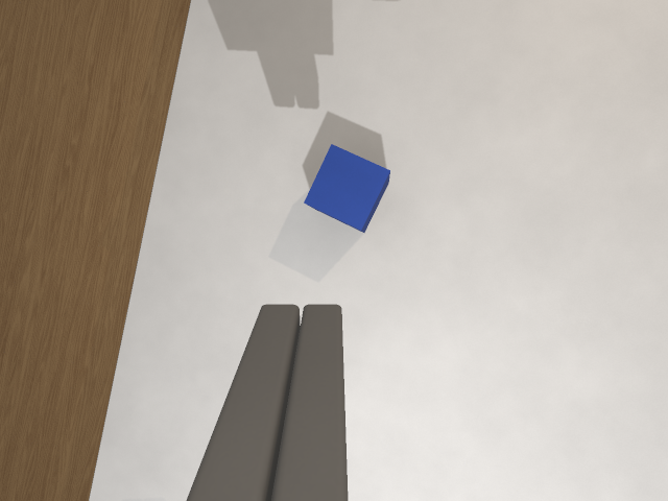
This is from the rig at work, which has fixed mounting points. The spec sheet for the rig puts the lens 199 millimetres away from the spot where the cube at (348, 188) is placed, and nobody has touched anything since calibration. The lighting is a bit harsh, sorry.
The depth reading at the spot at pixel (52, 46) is 1116 millimetres.
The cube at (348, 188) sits 199 millimetres from the camera.
